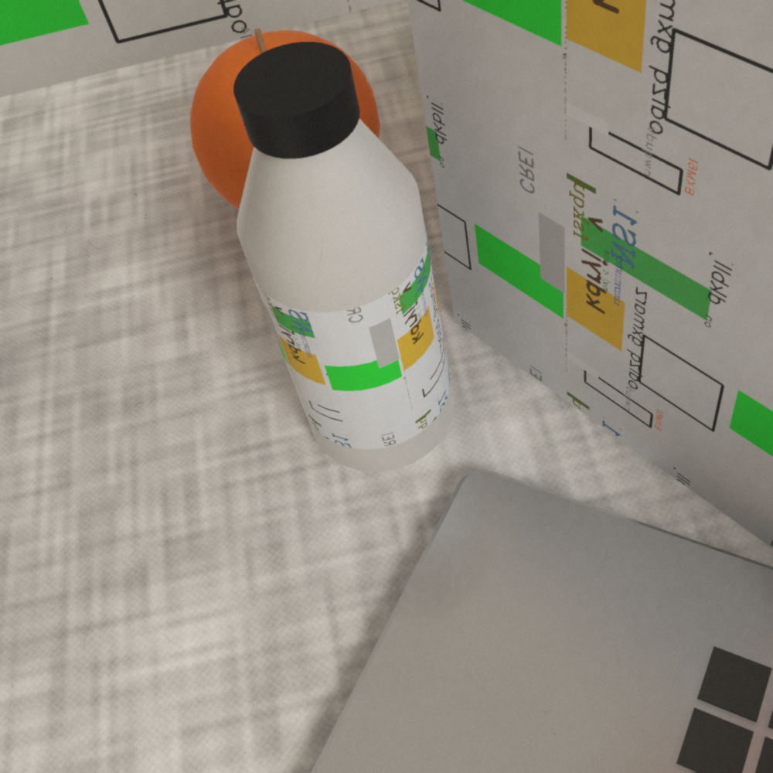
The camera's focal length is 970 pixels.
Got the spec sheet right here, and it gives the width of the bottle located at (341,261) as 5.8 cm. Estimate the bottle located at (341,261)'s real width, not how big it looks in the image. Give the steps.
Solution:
Real span ≈ 5.8 cm (given)
No estimate is needed, so the answer is 5.8 cm.
